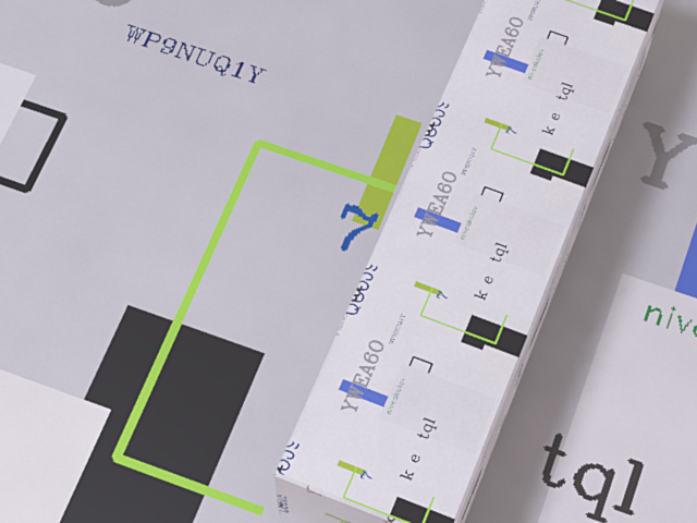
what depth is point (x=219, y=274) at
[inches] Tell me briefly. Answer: Point (x=219, y=274) sits 19 inches from the camera.
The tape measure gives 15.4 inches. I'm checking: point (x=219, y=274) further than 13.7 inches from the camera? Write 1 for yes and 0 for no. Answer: 1
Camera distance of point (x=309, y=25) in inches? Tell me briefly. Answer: The scene depth at point (x=309, y=25) is 16.5 inches.
